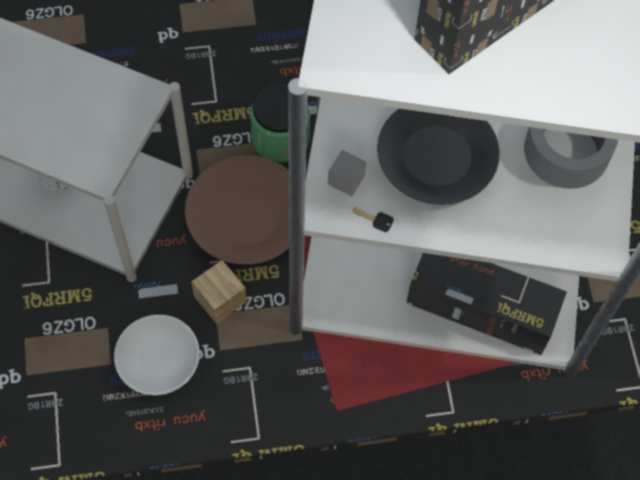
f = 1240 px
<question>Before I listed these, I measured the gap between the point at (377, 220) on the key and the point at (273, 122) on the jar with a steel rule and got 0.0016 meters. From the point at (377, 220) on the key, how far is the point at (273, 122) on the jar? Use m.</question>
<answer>0.0016 meters can't be right. It looks like about 0.38 meters.</answer>
